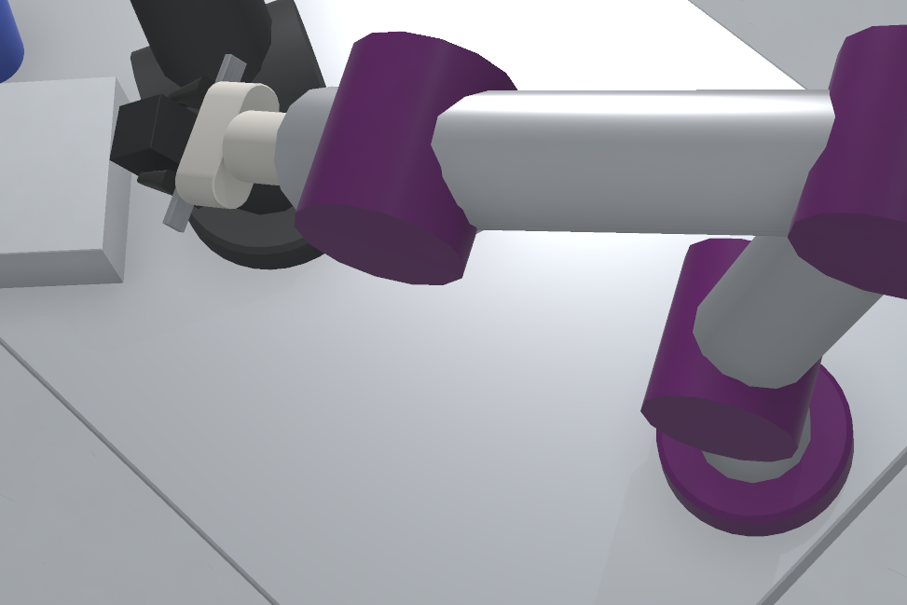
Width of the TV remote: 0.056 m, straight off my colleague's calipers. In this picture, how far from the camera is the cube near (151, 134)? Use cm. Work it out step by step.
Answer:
Real span ≈ 4.6 cm
Endpoints: (116, 122), (184, 148)
Apparent span = √((184 - 116)² + (148 - 122)²) = 73 px
Focal length ≈ 2830 px
Distance = focal length · real span / apparent span = 2830 · 4.6 / 73 = 178.3 cm
